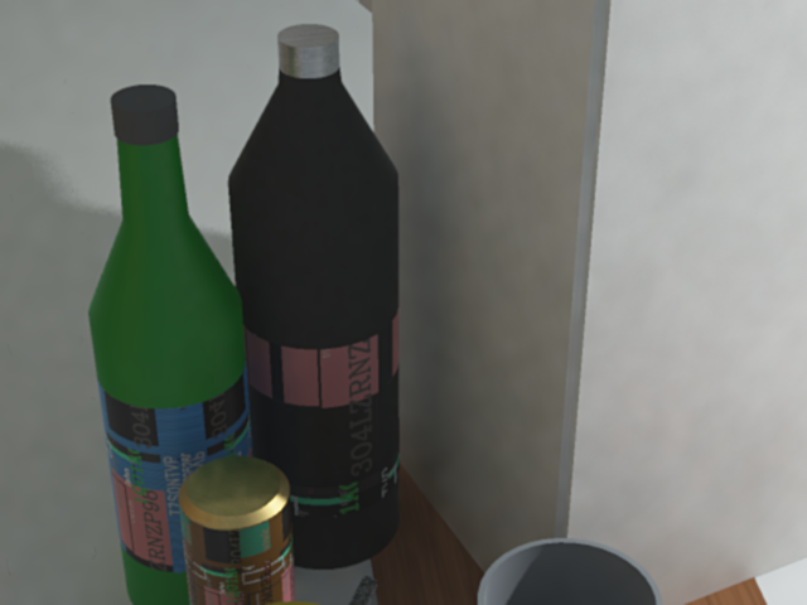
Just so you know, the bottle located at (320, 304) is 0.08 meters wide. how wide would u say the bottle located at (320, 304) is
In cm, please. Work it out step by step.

Actual span ≈ 8.0 cm (as stated)
There's nothing to calculate: the width is 8.0 cm.
